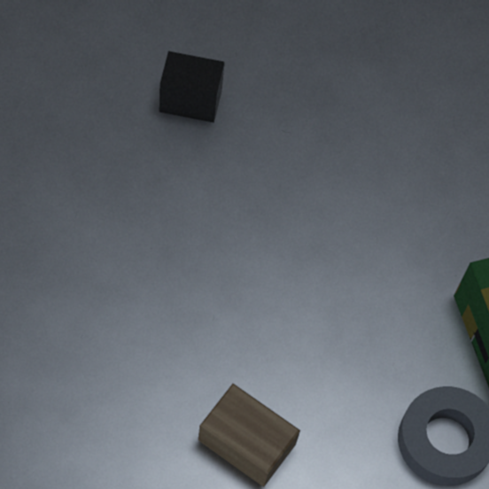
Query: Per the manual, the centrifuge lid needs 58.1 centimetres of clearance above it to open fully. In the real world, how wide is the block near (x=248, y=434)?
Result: 5.8 centimetres.
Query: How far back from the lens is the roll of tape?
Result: 97.7 centimetres.
